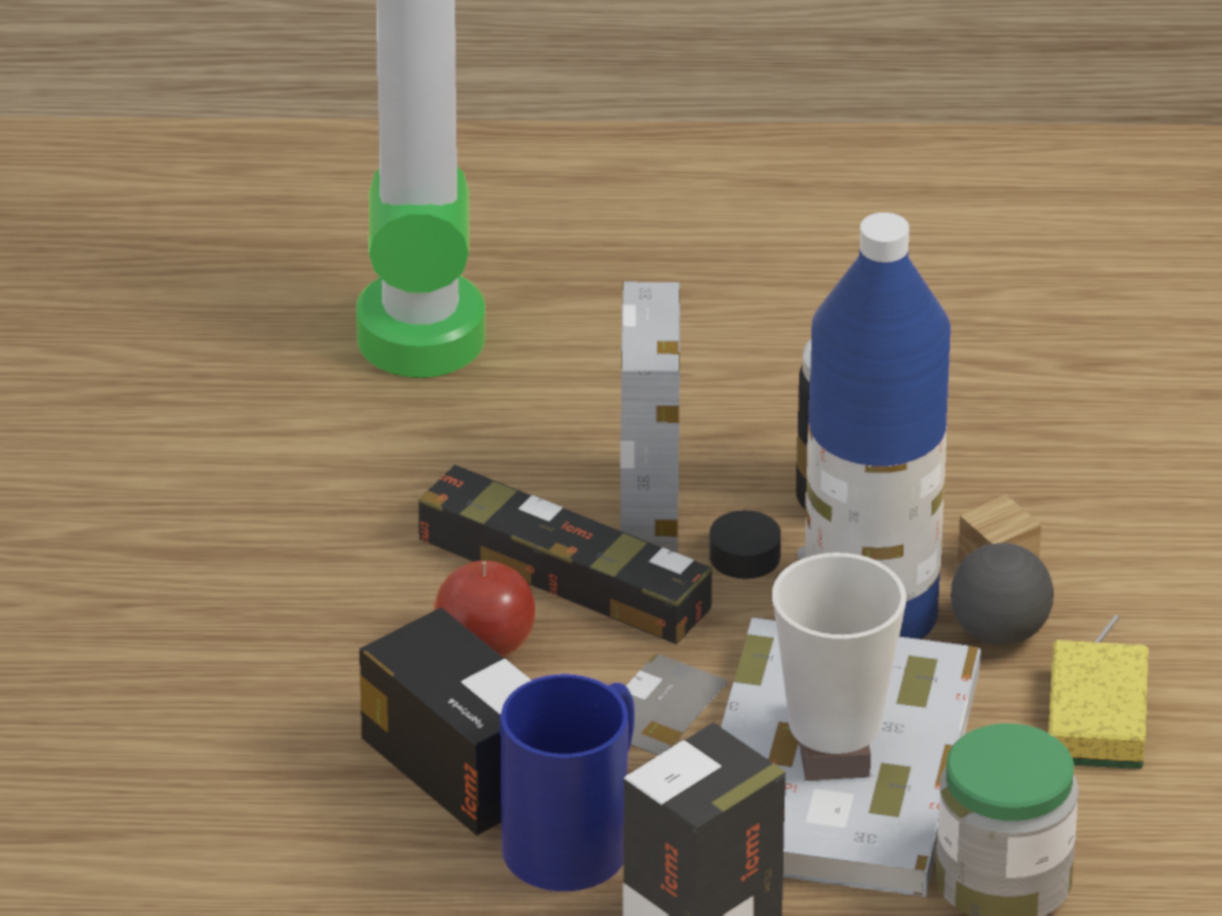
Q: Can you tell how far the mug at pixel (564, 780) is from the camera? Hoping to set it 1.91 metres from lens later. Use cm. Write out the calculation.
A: Physical size ≈ 13.4 cm
Edge pixels: (567, 675), (567, 890)
Size in pixels = 890 - 675 = 215 px
Focal length ≈ 6530 px
Depth = focal length · physical size / size in pixels = 6530 · 13.4 / 215 = 407.0 cm
